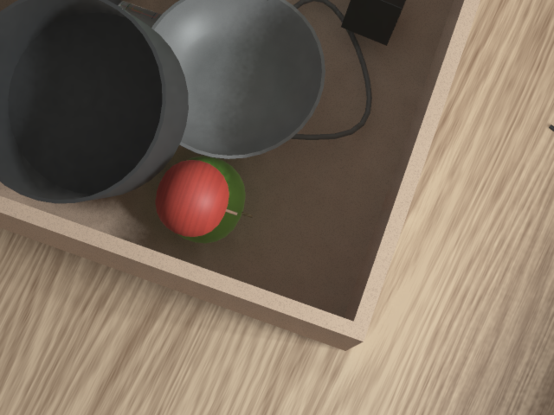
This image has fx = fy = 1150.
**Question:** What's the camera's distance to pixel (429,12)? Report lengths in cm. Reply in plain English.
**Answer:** Somewhere near 111.7 cm.

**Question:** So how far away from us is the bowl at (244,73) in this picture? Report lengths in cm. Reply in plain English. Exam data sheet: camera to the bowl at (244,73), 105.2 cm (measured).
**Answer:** The depth is 105.2 cm.

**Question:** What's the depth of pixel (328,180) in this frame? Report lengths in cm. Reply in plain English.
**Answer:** 109 cm.

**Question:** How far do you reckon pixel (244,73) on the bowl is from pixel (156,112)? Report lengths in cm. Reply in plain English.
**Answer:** 10.5 cm

